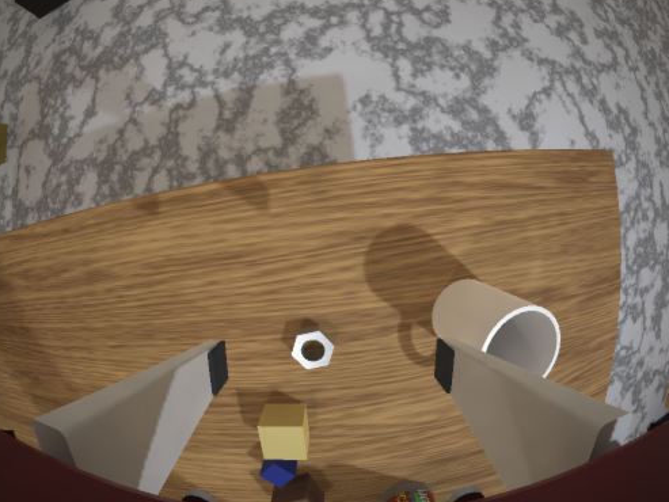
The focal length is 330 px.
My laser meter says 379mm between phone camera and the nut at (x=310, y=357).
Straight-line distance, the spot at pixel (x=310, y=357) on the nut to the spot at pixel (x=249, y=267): 131mm.
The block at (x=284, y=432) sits 345mm from the camera.
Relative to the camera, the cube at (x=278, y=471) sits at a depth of 371mm.
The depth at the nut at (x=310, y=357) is 379mm.
